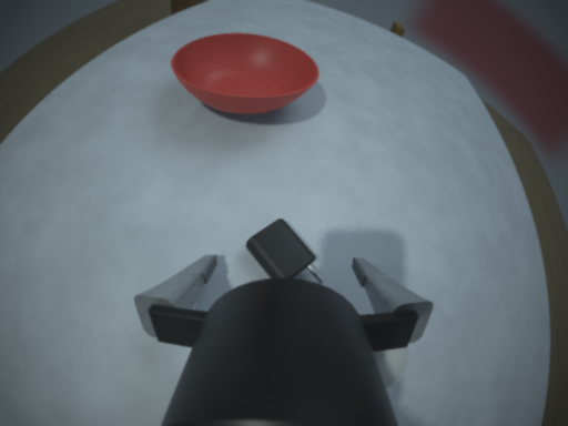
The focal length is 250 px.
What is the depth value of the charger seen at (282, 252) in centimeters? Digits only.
16.5

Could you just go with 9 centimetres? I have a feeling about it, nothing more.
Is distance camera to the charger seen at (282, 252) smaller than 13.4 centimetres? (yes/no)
no

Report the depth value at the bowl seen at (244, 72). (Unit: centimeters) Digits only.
28.4

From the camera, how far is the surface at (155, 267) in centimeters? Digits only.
15.7

